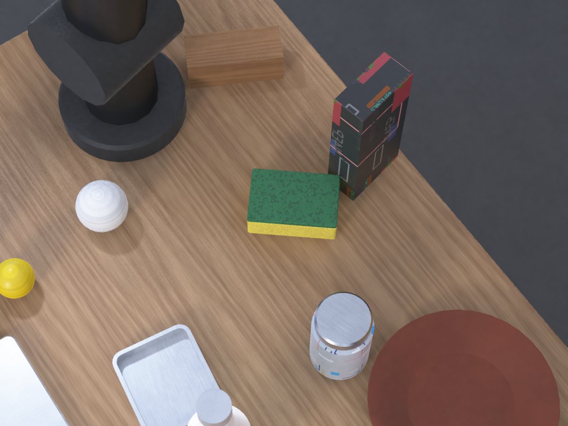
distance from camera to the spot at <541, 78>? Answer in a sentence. The spot at <541, 78> is at a depth of 87.4 in.
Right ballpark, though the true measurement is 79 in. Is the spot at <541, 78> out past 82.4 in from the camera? no
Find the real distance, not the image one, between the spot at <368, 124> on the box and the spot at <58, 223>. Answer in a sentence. The distance from the spot at <368, 124> on the box to the spot at <58, 223> is 13.2 in.
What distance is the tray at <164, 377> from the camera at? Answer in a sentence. The z-distance from the camera to the tray at <164, 377> is 43.9 in.
